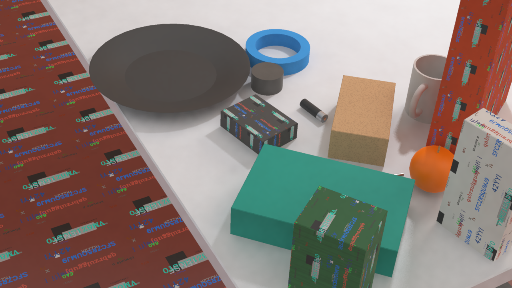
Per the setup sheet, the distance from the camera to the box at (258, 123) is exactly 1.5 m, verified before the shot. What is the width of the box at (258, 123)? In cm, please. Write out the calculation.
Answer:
Depth = 150.0 cm (from the question)
Edge pixels: (233, 105), (285, 144)
Span in pixels = sqrt((285 - 233)^2 + (144 - 105)^2) = 65 px
Focal length ≈ 740 px
True span = depth * span in pixels / focal length = 150.0 * 65 / 740 = 13.2 cm
